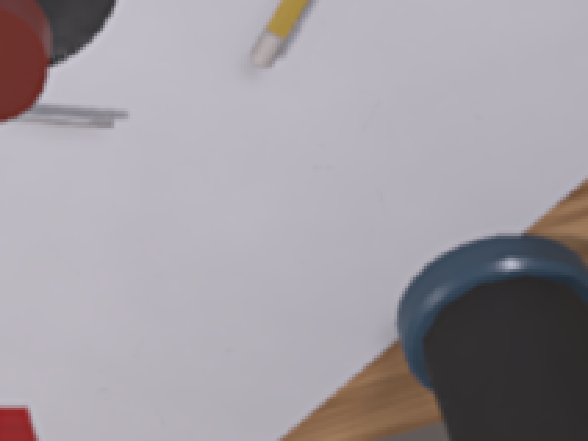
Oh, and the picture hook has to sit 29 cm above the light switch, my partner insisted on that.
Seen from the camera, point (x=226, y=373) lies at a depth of 53.3 cm.
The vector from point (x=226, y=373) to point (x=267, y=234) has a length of 8.6 cm.
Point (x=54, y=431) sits 54.4 cm from the camera.
